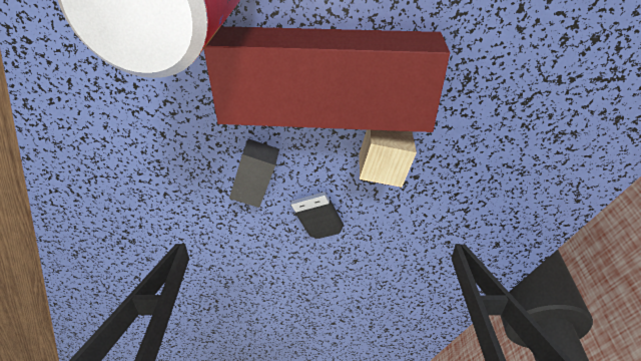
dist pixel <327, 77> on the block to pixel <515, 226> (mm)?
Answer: approx. 241 millimetres
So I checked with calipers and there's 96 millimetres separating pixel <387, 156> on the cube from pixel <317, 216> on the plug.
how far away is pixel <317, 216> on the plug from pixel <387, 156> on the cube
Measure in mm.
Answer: 96 millimetres
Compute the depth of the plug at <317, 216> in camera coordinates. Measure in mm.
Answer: approx. 340 millimetres
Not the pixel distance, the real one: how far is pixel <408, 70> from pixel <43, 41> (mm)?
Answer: approx. 240 millimetres
